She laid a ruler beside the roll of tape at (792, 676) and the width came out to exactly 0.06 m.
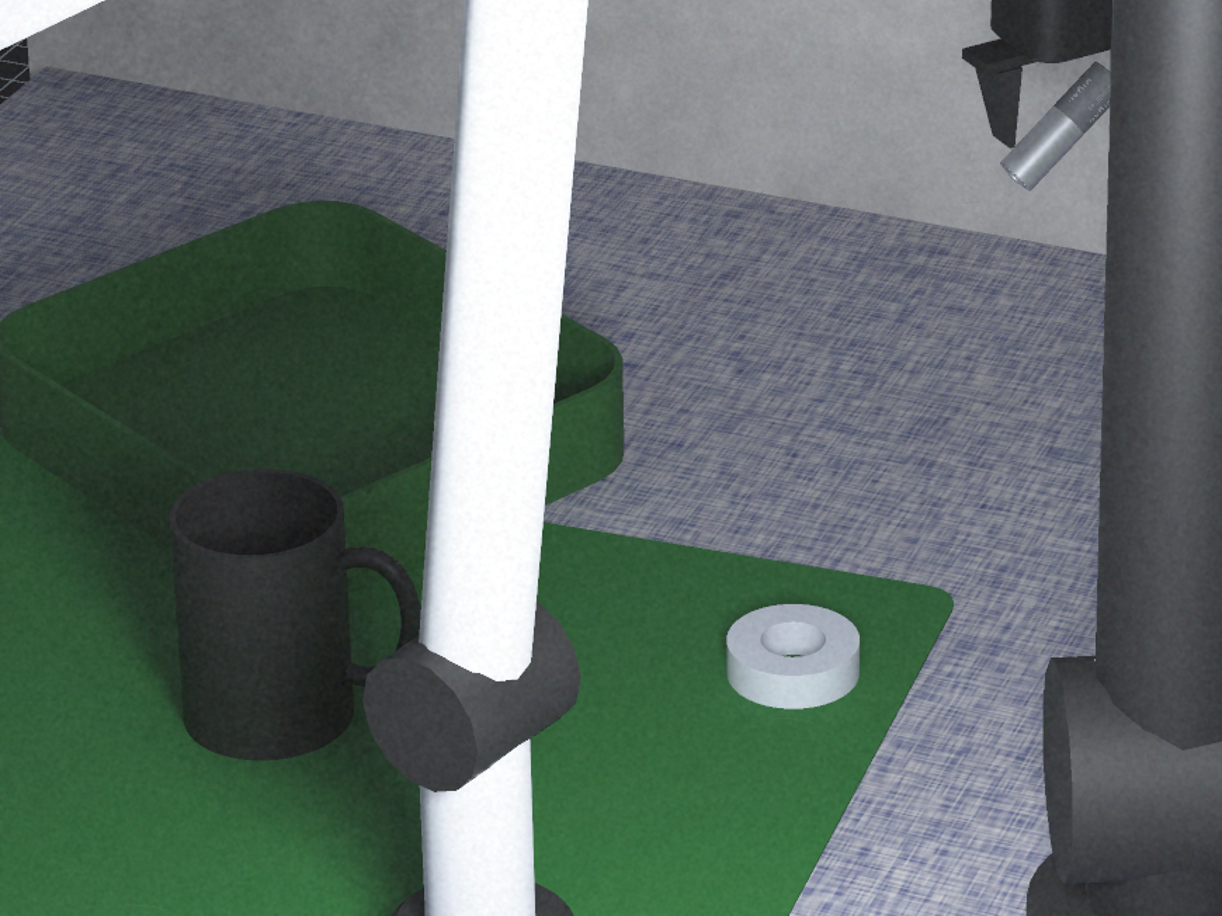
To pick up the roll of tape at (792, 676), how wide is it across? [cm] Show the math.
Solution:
Actual size ~ 6.0 cm (your figure)
No estimate is needed, so the answer is 6.0 cm.
